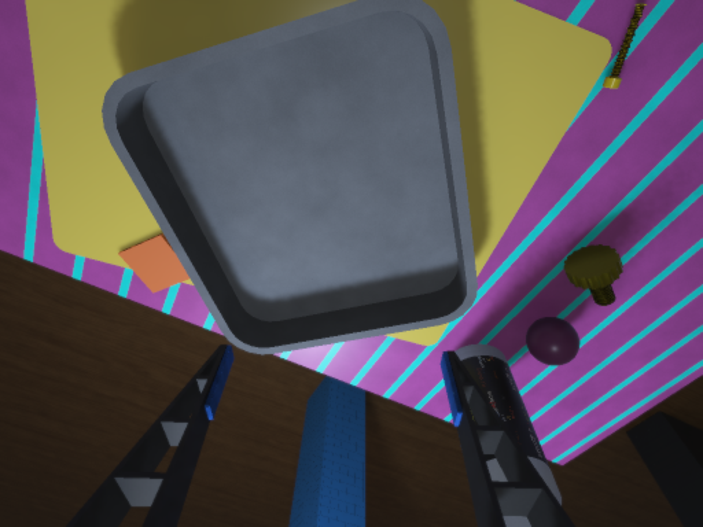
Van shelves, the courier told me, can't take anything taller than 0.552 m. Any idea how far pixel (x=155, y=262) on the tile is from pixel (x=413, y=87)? 0.252 m
